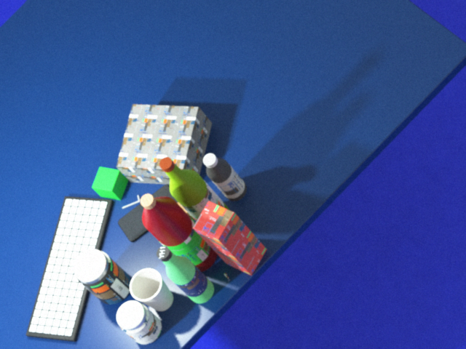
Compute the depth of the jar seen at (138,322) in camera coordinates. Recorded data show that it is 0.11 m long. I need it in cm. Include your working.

Physical size ≈ 11.0 cm, as given
Opposite edges: (120, 306), (156, 338)
Size in the image = √((156 − 120)² + (338 − 306)²) = 48 px
Focal length ≈ 1810 px
Distance from the camera = focal length × physical size ÷ size in the image = 1810 × 11.0 ÷ 48 = 414.8 cm
